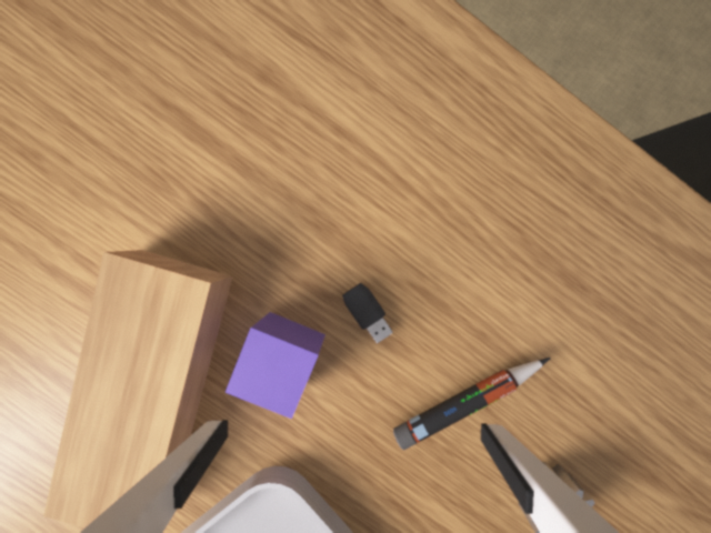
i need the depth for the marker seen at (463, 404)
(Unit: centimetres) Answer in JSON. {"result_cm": 20.8}
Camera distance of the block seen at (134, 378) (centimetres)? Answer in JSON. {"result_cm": 19}
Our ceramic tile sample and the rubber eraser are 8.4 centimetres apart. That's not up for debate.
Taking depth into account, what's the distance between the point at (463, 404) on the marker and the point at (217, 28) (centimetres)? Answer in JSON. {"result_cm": 27.2}
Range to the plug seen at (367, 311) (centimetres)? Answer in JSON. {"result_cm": 20.8}
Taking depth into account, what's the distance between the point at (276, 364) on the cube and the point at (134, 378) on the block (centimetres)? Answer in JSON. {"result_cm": 8.1}
